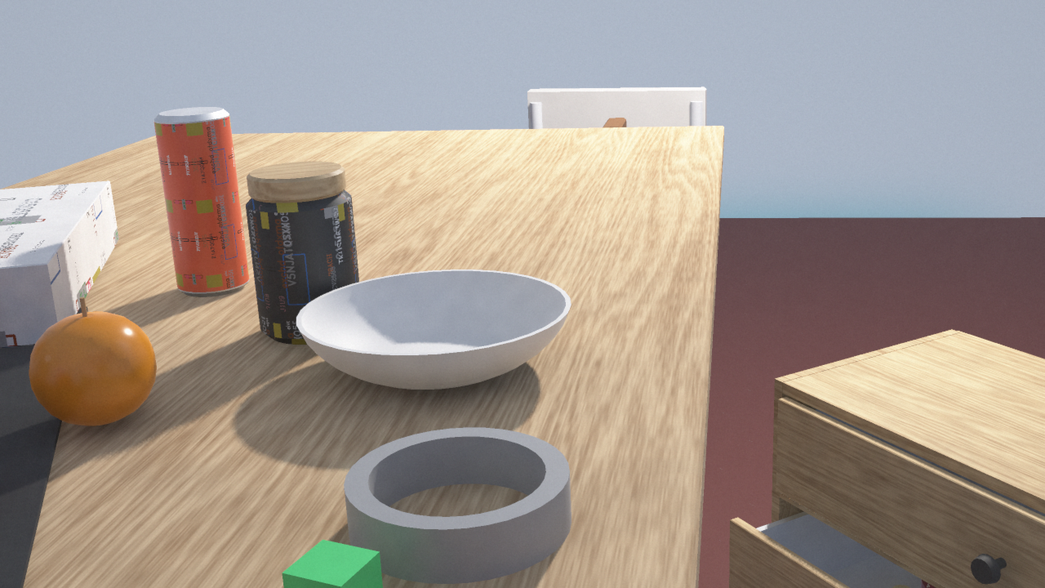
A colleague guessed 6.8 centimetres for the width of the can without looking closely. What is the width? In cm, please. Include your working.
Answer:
Distance from the camera ≈ 82.0 cm
Opposite edges: (166, 206), (239, 197)
Apparent size = √((239 - 166)² + (206 - 197)²) = 74 px
Focal length ≈ 1130 px
True size = distance from the camera · apparent size / focal length = 82.0 · 74 / 1130 = 5.4 cm
